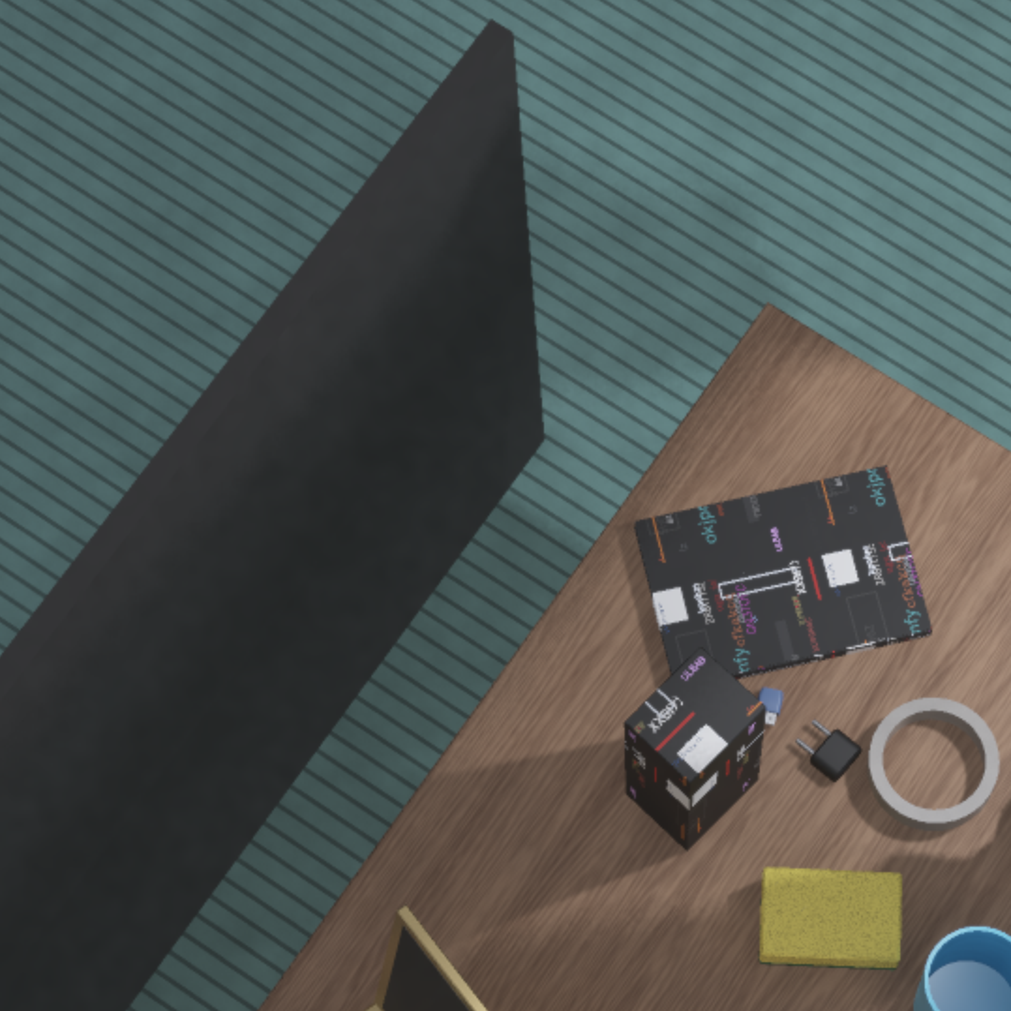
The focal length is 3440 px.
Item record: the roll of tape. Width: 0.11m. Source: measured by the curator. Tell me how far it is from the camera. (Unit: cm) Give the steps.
Physical span: about 11.0 cm (as stated)
Edges: (867, 764), (998, 764)
Apparent span = 998 - 867 = 131 px
Depth = focal length * physical span / apparent span = 3440 * 11.0 / 131 = 288.9 cm
